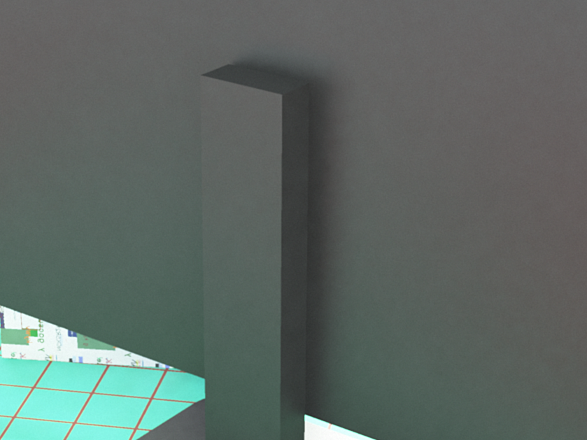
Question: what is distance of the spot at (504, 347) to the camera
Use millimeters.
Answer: 898mm

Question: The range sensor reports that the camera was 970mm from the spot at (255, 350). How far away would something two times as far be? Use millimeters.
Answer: 1940mm

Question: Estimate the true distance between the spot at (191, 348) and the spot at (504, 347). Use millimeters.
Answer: 223mm

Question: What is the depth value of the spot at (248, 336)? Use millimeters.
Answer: 969mm

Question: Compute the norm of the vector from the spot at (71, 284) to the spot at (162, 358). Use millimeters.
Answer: 80mm

